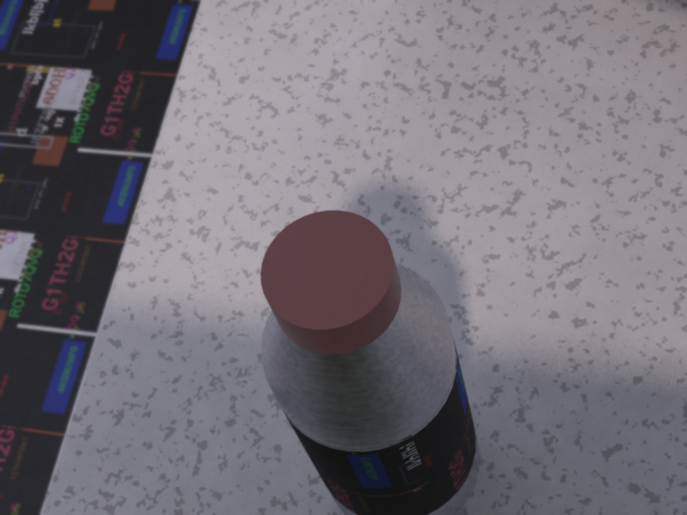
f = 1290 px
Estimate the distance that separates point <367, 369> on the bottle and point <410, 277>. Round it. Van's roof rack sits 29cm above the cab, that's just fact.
3cm
